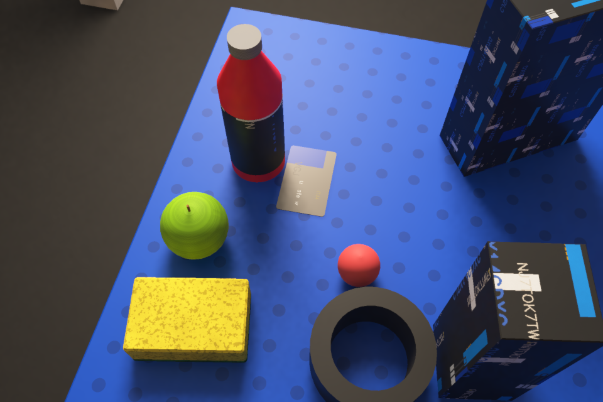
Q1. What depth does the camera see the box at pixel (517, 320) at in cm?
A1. 37.7cm

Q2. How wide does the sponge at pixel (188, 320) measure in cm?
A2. 7.7cm

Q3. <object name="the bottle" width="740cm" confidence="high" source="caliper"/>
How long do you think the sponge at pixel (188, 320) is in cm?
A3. 11.3cm

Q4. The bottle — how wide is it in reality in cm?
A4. About 5.9cm, going by the photo. Is 740cm a typo?

